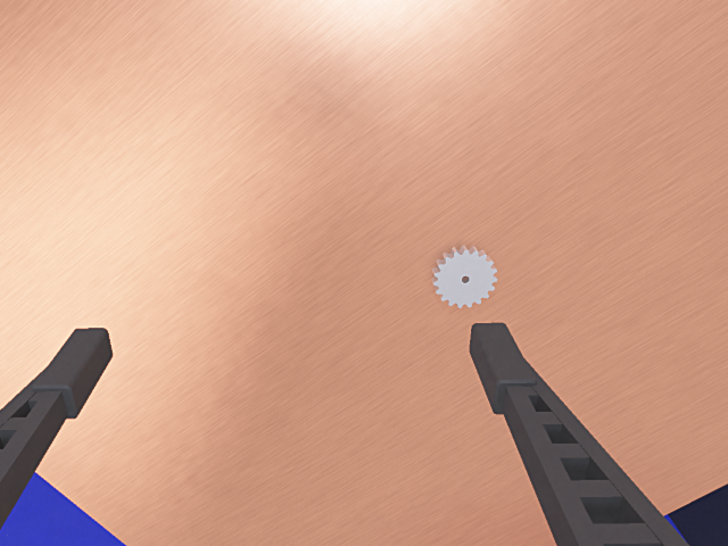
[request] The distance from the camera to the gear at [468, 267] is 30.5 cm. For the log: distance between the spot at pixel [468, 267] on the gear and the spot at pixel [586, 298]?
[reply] 7 cm
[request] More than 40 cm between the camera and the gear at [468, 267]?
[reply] No.
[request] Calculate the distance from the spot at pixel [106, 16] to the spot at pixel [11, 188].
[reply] It comes to 9.8 cm.
